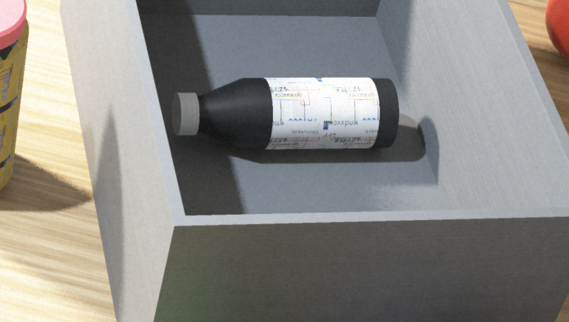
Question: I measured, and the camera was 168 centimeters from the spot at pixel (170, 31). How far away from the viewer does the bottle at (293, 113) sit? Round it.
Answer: About 155 centimeters.

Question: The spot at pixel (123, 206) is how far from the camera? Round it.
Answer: About 138 centimeters.

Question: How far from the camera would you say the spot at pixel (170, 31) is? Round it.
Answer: 168 centimeters.

